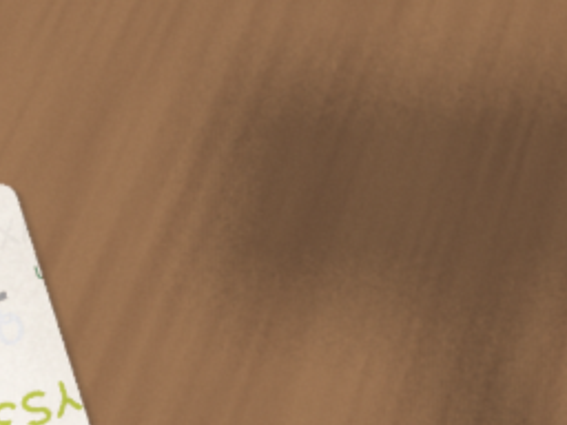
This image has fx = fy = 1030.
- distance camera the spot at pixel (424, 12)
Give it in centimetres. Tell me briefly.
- 18.2 cm, roughly.
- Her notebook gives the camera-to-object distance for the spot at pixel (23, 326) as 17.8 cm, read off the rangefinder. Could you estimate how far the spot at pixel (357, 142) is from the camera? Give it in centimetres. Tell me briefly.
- The depth is 19 cm.
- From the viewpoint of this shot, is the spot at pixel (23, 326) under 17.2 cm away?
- No.
